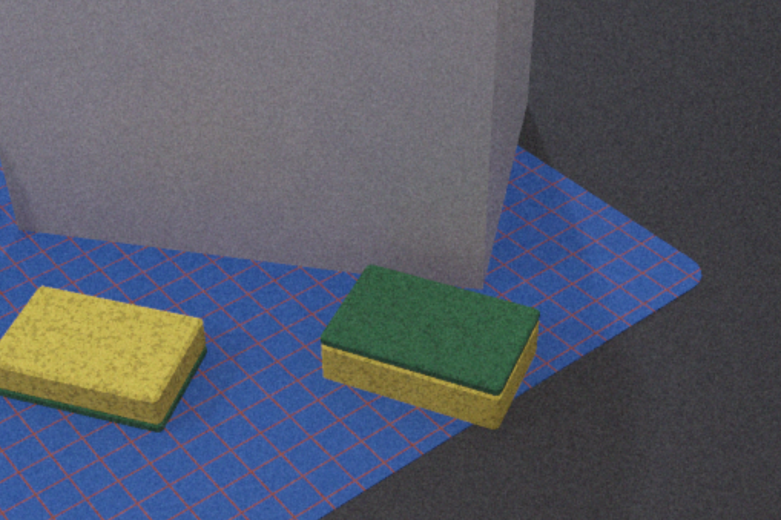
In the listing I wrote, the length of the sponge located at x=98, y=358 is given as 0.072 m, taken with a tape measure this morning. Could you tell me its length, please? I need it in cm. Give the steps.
True size ≈ 7.2 cm (as stated)
There's nothing to calculate: the length is 7.2 cm.
